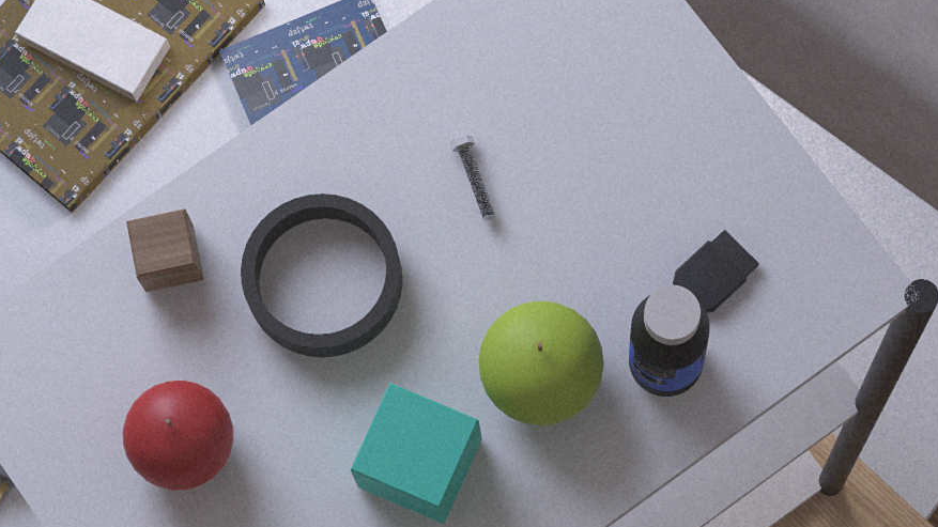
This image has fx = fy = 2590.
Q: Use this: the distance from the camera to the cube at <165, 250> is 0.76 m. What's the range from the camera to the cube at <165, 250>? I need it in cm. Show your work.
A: Depth = 76.0 cm (as stated)
Answer: 76.0 cm
